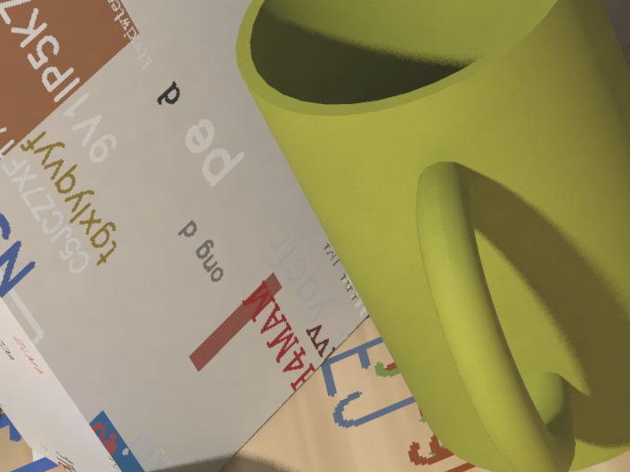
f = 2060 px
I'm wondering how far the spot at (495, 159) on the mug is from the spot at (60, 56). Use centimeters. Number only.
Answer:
9.2
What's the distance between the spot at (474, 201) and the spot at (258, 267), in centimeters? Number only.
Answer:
9
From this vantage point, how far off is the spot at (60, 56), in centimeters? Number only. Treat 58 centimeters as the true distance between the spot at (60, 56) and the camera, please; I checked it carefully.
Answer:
58
